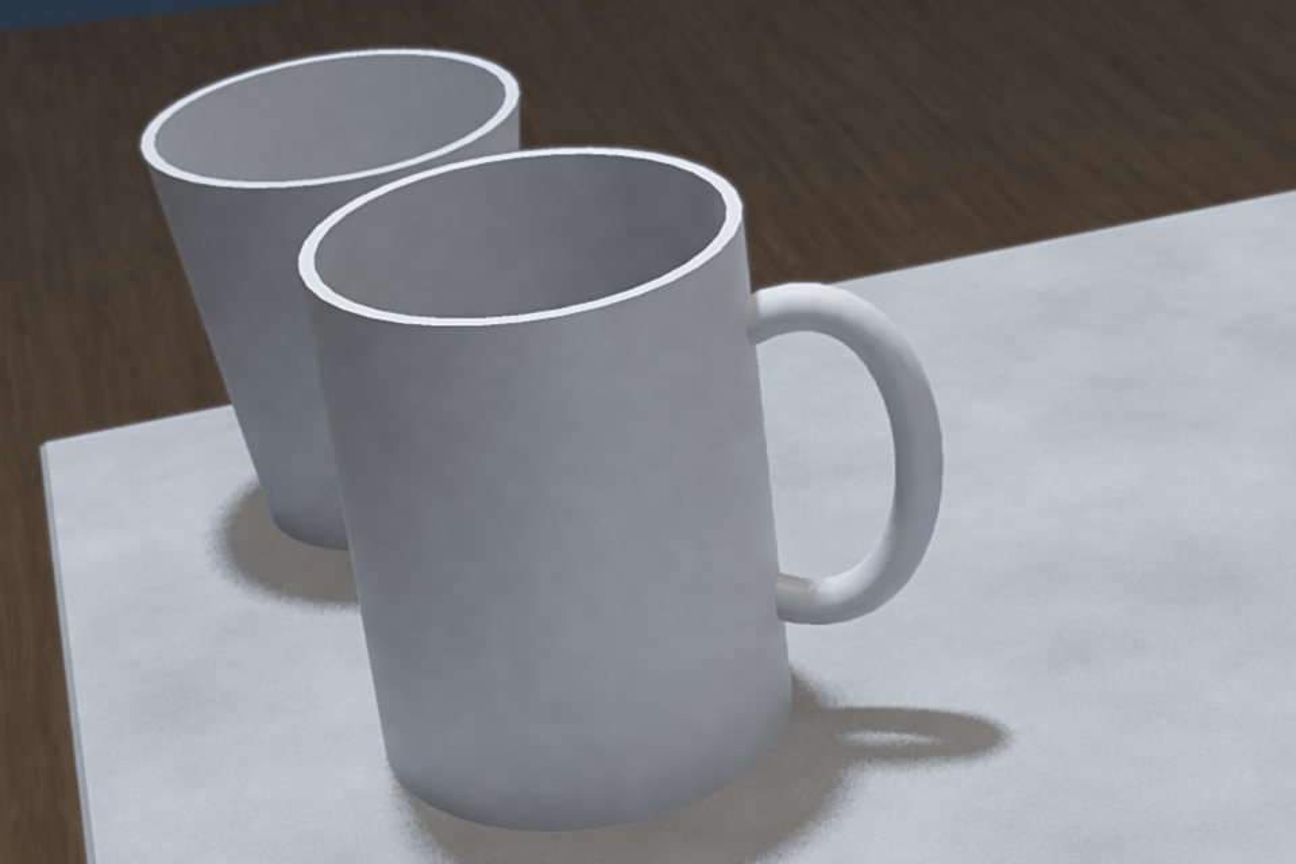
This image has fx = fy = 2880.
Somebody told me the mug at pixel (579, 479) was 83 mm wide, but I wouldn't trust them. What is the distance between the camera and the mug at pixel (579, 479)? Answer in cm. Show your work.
Real span ≈ 12.3 cm
Edges: (346, 528), (939, 421)
Span in the image = sqrt((939 - 346)^2 + (528 - 421)^2) = 603 px
Depth = focal length * real span / span in the image = 2880 * 12.3 / 603 = 58.7 cm
